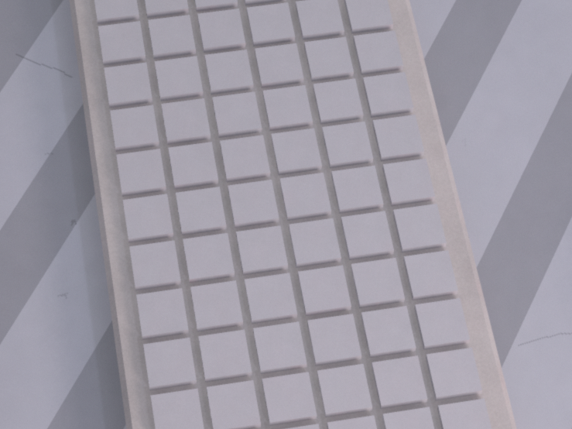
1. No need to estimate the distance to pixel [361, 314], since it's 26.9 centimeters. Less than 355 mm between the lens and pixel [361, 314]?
Yes
